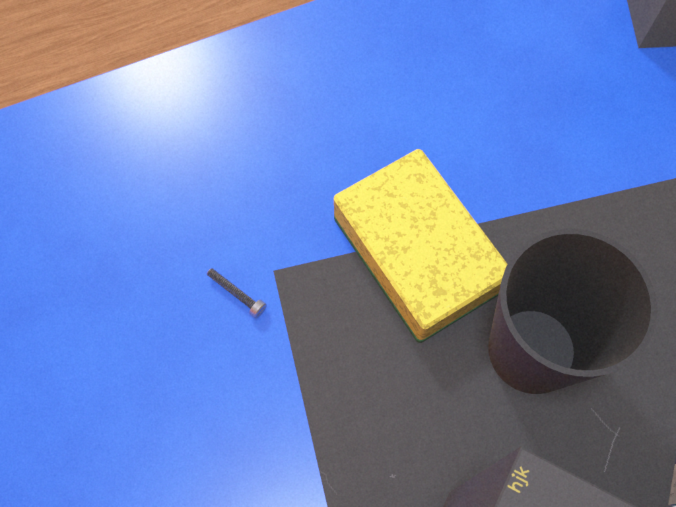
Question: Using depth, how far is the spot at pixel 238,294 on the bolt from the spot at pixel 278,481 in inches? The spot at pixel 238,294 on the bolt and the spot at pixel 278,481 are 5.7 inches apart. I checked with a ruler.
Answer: 5.7 inches

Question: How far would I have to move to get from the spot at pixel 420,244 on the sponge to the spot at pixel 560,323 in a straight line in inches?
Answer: around 5 inches

